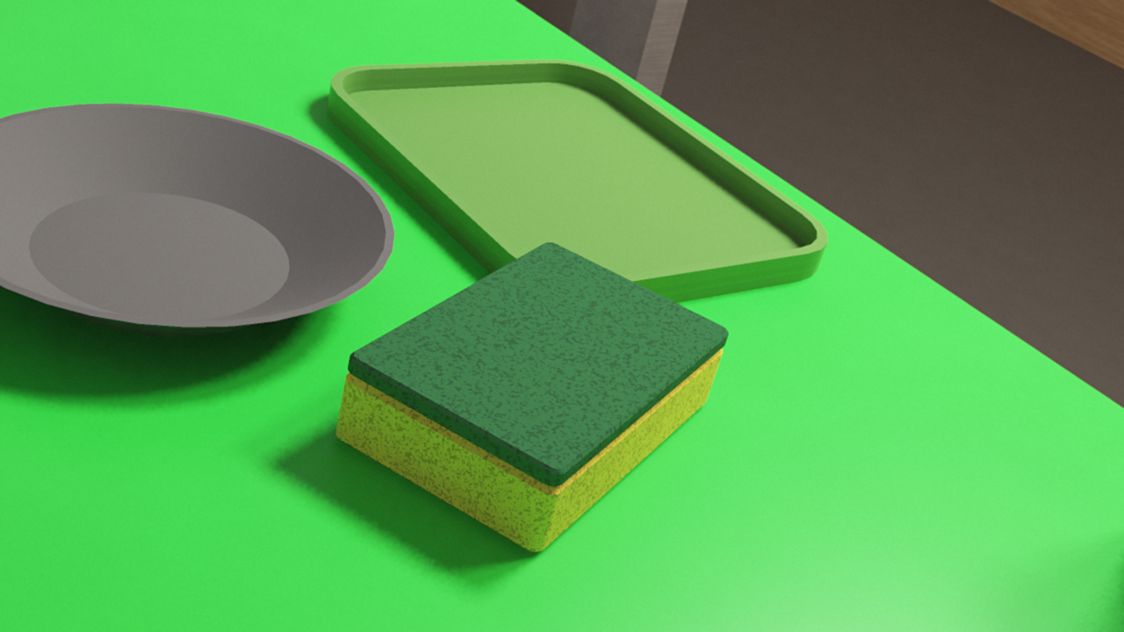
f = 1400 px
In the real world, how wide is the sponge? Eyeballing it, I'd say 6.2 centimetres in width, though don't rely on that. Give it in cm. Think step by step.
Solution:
Distance ≈ 41.7 cm
Edges: (417, 315), (649, 452)
Apparent size = √((649 − 417)² + (452 − 315)²) = 269 px
Physical size = distance × apparent size ÷ focal length = 41.7 × 269 ÷ 1400 = 8.0 cm
